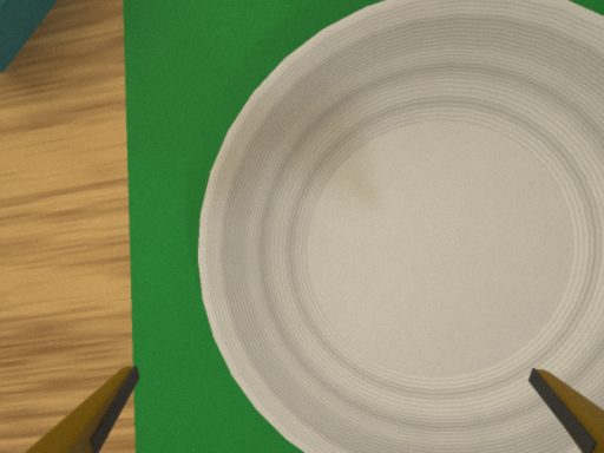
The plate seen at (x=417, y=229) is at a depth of 15.4 cm.
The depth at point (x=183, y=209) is 16.6 cm.
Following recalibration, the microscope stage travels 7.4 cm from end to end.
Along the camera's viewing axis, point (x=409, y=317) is 15.8 cm out.
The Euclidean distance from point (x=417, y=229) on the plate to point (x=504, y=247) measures 3.9 cm.
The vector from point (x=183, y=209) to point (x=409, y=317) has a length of 11.9 cm.
